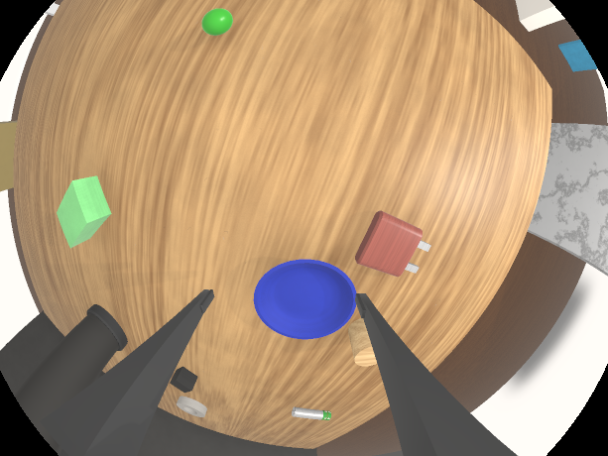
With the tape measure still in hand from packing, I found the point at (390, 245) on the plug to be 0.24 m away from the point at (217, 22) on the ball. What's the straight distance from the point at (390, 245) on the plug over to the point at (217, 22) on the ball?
0.24 m

